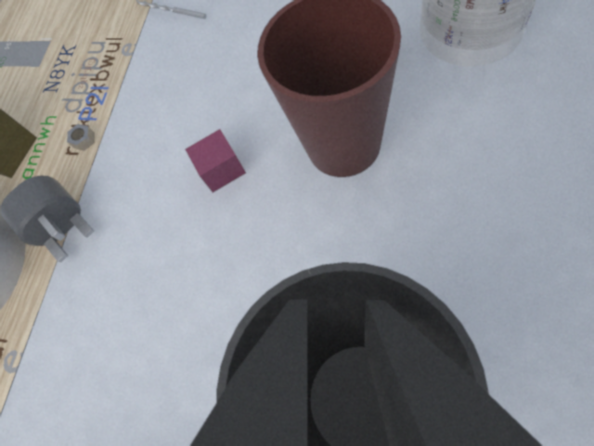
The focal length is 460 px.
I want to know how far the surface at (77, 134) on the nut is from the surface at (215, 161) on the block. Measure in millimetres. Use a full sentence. A straight line from the surface at (77, 134) on the nut to the surface at (215, 161) on the block would be 125 millimeters long.
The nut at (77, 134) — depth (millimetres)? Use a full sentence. Measured from the camera, the nut at (77, 134) is 332 millimeters away.
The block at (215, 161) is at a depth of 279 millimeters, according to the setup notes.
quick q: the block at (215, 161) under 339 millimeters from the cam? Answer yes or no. yes
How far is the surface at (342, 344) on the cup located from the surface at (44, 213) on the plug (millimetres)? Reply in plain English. Straight-line distance, the surface at (342, 344) on the cup to the surface at (44, 213) on the plug: 195 millimeters.
